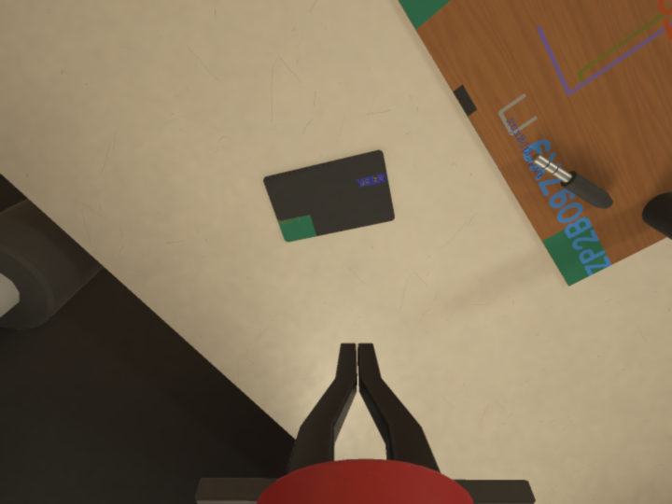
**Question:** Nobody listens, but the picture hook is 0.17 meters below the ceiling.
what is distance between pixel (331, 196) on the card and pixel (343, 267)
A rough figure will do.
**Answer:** roughly 0.06 meters

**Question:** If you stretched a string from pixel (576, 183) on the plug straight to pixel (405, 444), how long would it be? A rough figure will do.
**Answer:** roughly 0.21 meters

